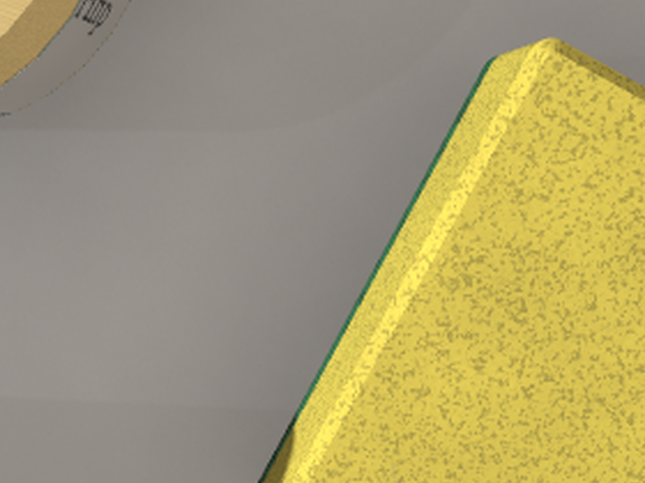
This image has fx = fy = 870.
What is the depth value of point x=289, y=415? 170 mm
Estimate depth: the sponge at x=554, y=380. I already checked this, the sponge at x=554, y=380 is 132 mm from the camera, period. 132 mm
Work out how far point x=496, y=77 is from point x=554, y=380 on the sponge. 49 mm
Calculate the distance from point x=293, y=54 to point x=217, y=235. 35 mm
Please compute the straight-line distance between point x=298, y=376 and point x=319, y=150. 43 mm
